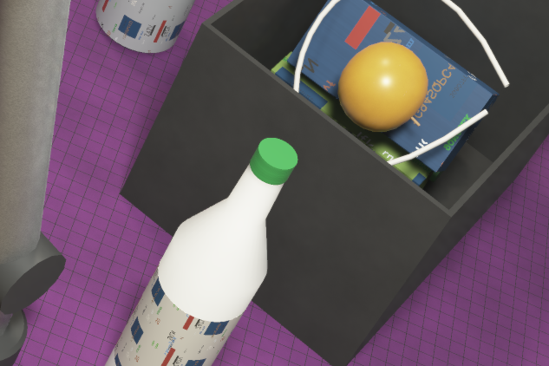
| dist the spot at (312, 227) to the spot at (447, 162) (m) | 0.19 |
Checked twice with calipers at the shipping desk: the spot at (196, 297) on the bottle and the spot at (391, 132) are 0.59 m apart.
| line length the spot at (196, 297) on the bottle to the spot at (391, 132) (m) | 0.59 |
